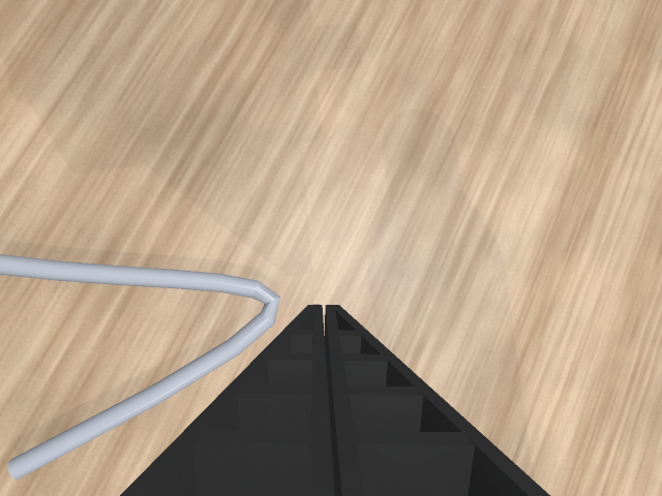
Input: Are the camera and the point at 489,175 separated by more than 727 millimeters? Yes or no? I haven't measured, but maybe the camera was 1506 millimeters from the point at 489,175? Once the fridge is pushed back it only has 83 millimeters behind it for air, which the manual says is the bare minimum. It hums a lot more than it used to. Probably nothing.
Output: No
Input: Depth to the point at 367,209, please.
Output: 169 millimeters
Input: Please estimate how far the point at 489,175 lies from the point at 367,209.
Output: 59 millimeters
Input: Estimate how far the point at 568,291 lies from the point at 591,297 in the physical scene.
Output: 12 millimeters
